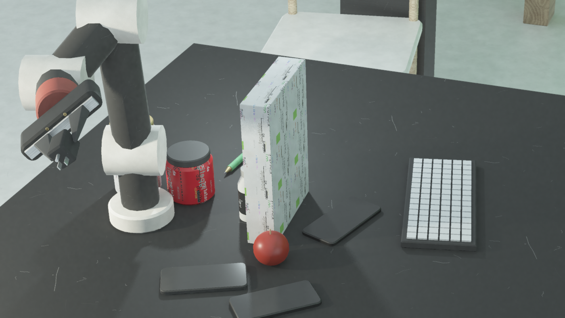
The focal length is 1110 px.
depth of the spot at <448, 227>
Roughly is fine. 2m
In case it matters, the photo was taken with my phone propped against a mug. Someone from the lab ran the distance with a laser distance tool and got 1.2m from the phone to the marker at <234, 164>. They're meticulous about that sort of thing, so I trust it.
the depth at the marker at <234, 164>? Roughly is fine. 1.2m
